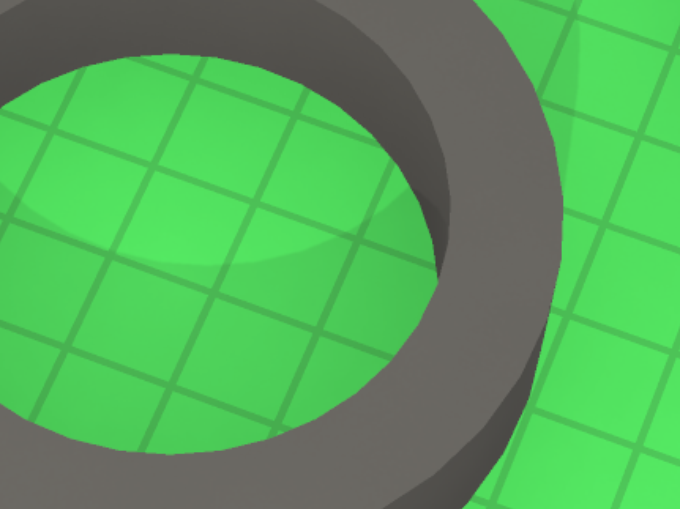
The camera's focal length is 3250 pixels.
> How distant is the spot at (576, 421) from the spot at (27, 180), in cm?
8.6
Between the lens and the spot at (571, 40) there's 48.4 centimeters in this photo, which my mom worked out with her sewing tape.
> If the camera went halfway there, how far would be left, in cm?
24.2
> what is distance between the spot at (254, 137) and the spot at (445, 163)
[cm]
3.9
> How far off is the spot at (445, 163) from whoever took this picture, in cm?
44.5
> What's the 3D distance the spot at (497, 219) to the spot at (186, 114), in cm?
5.7
